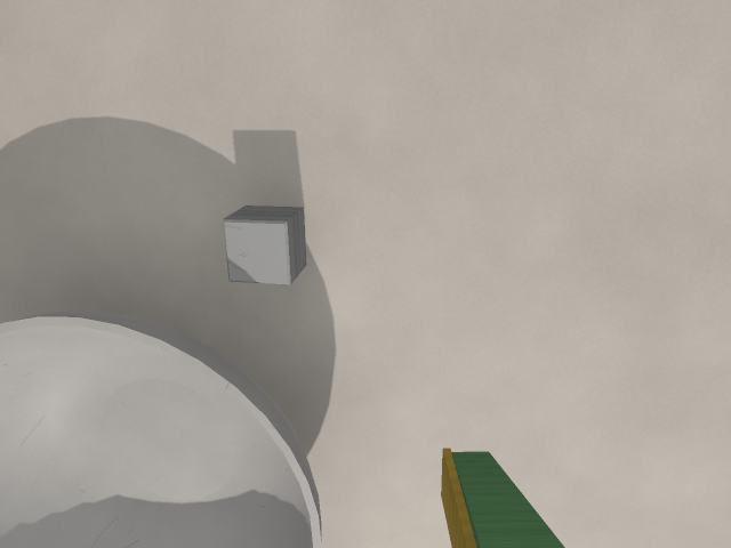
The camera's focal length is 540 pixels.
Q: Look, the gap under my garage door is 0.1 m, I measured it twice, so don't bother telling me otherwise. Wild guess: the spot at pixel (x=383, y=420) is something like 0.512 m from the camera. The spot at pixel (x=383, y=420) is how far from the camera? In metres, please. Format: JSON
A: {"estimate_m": 0.213}
